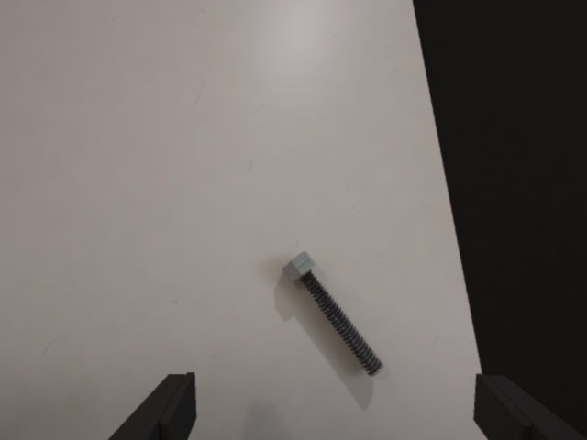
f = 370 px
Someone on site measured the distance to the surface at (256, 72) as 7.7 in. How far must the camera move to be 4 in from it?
3.7 in
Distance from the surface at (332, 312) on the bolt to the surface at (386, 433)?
2.1 in
